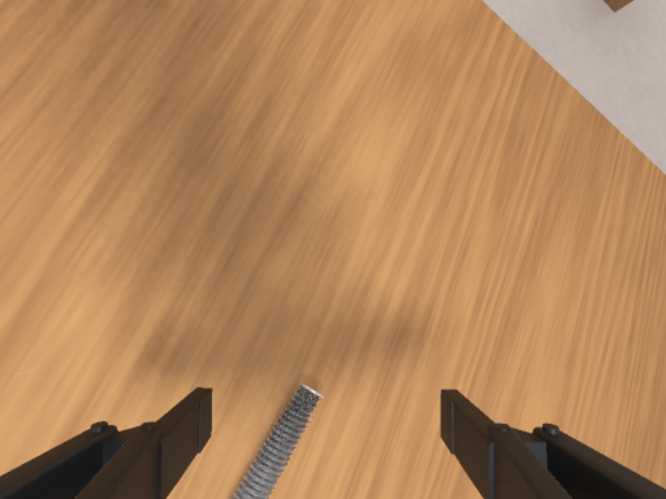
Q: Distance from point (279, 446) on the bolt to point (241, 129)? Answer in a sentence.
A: That's roughly 8.1 inches.
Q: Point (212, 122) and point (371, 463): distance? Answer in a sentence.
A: They're about 10.4 inches apart.
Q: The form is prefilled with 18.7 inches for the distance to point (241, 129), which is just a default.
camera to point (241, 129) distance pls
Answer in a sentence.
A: It's about 10.6 inches away.
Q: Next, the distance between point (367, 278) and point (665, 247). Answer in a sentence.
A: I'd say 15.7 inches.
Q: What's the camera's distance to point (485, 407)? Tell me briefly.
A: Somewhere near 12.9 inches.
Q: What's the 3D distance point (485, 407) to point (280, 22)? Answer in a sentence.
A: That's roughly 13.7 inches.
